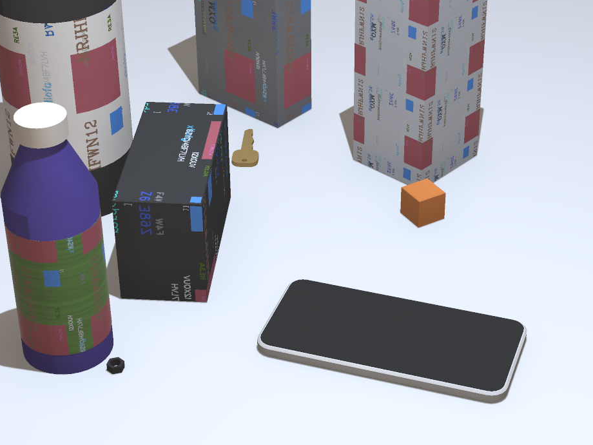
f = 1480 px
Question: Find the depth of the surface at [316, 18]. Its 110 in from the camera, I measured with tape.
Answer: 110 in

